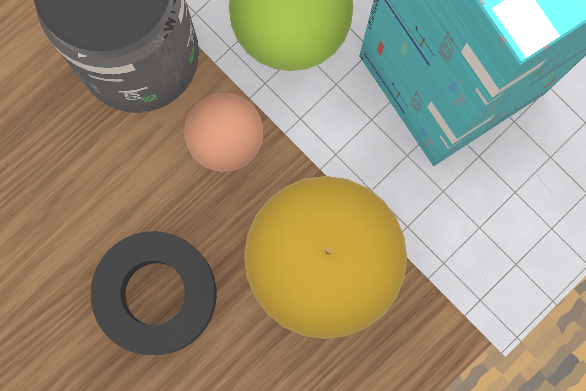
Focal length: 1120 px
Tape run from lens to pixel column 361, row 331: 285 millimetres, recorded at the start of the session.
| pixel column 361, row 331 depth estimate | 285 millimetres |
